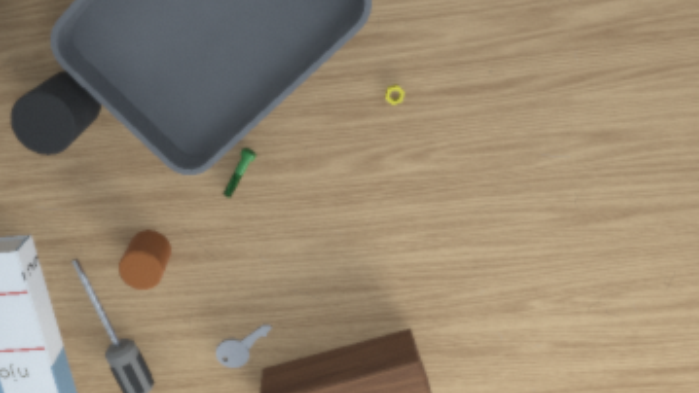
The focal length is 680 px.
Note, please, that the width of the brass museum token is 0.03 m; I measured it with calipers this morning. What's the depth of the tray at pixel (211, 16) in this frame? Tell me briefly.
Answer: 0.368 m.
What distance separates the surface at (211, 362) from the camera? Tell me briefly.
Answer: It's roughly 0.461 m from the lens.
